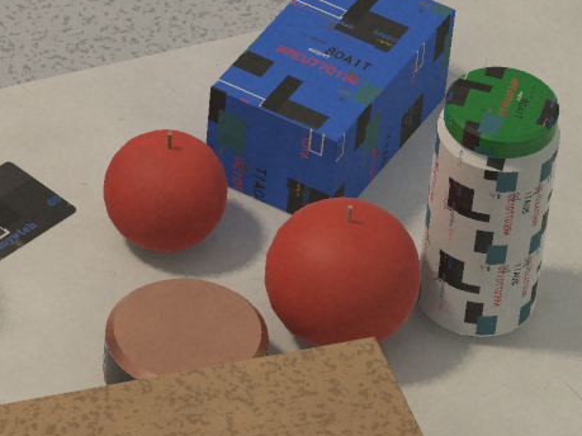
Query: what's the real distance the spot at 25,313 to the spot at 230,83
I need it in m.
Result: 0.17 m.
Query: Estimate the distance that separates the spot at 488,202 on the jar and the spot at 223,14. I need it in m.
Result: 1.36 m.
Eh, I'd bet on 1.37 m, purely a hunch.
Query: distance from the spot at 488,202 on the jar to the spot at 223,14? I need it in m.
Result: 1.36 m.
